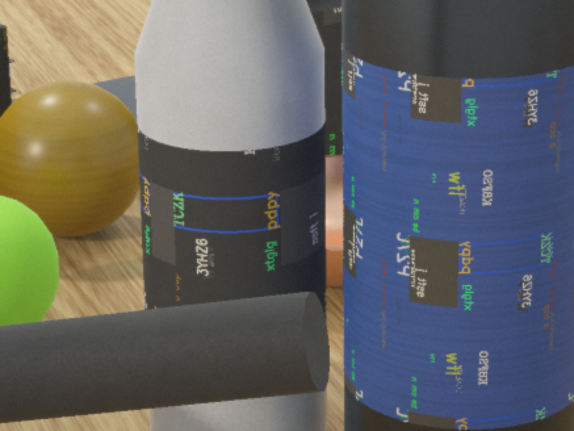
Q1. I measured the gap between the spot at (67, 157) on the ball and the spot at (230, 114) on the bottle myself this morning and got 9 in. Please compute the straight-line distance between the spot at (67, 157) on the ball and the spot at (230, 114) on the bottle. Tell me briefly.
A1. I'll go with the given 9 in.

